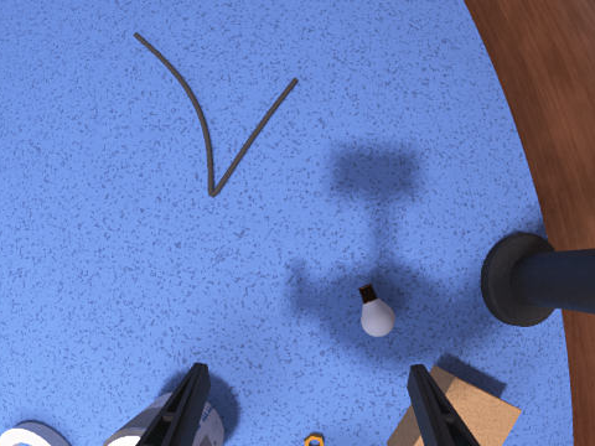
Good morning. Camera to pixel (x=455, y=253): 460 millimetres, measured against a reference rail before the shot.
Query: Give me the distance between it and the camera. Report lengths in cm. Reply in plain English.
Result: The answer is 46 cm.
